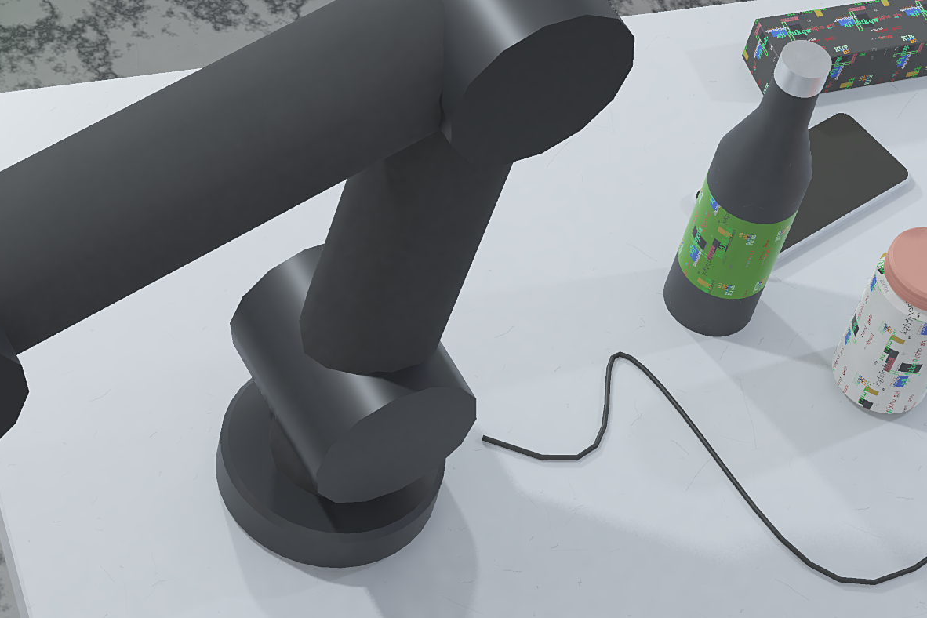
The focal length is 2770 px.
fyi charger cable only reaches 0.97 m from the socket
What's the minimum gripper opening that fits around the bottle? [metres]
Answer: 0.06
